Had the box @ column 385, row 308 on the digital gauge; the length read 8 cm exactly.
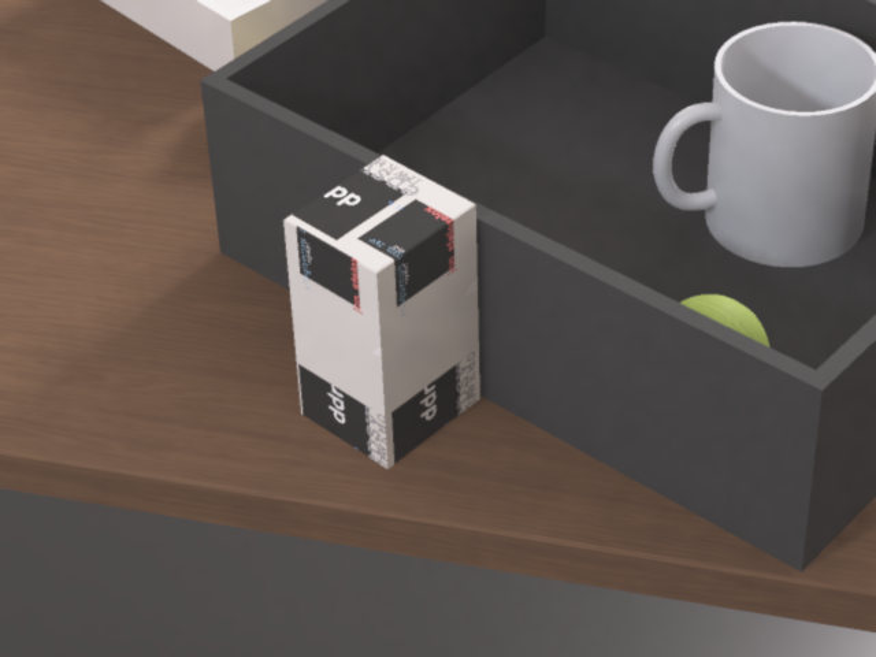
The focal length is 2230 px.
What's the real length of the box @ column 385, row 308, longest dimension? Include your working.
Actual size = 8.0 cm (as stated)
There's nothing to calculate: the length is 8.0 cm.
